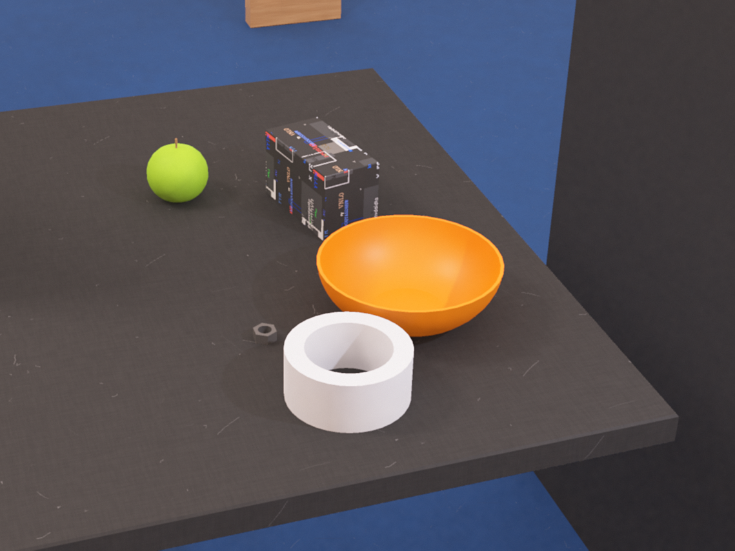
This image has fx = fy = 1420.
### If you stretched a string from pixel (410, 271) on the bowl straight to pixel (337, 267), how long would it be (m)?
0.08 m.

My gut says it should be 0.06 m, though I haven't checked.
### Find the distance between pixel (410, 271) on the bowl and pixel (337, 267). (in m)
0.08 m.

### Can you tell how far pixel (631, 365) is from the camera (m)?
1.27 m.

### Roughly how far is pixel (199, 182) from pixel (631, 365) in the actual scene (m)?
0.49 m.

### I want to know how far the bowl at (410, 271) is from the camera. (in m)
1.38 m.

